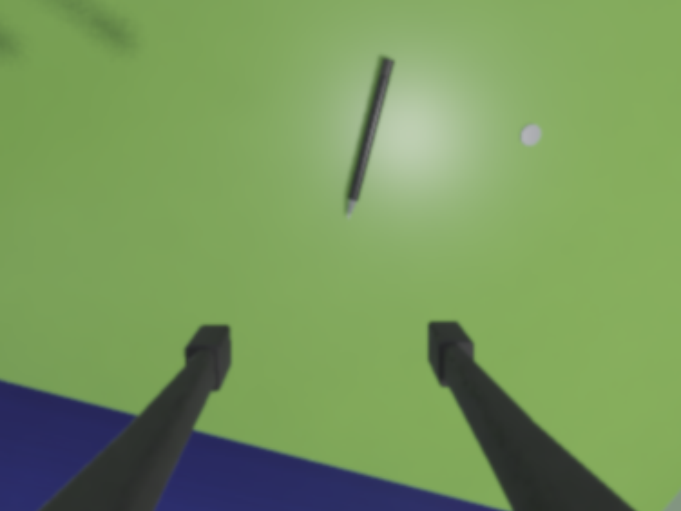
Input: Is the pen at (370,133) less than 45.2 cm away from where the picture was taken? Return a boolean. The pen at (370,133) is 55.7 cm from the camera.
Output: False
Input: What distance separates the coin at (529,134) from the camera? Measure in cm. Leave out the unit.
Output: 60.8
